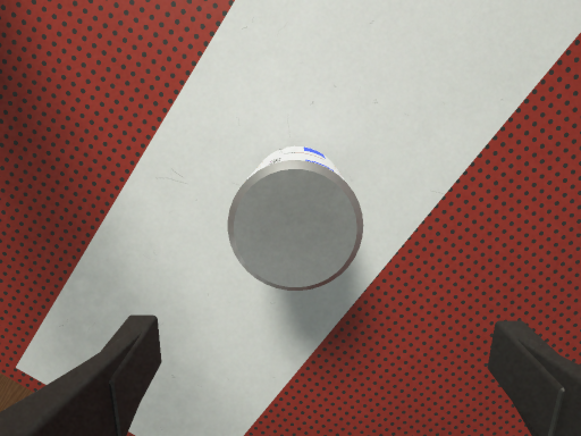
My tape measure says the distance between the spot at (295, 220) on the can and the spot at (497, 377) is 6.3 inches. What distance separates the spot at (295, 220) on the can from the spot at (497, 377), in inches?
6.3
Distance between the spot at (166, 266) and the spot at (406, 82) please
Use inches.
13.3
